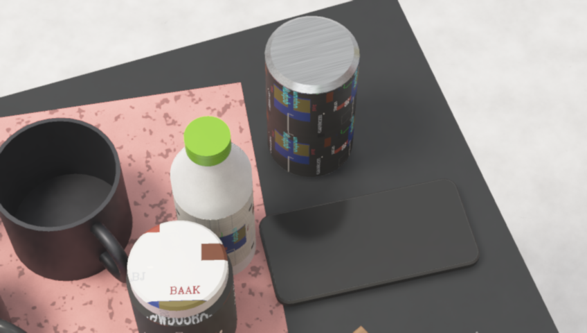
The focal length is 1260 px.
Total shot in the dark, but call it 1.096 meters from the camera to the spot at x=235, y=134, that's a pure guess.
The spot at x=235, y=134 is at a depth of 0.982 meters.
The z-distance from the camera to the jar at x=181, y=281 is 0.81 meters.
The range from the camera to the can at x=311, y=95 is 0.862 meters.
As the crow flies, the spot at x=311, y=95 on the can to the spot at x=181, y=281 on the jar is 0.157 meters.
